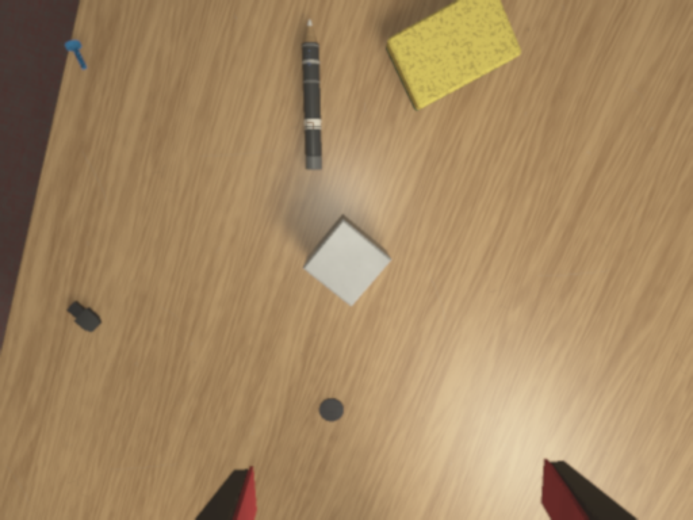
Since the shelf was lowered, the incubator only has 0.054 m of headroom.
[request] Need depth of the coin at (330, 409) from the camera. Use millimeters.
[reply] The depth is 447 millimetres.
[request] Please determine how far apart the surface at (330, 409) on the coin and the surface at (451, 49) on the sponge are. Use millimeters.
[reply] Somewhere around 342 millimetres.
